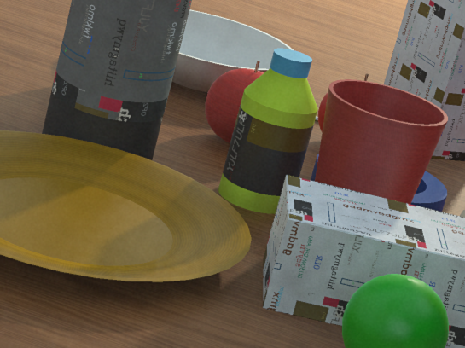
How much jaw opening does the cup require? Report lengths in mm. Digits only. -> 83
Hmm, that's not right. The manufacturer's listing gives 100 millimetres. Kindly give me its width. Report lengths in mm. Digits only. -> 100
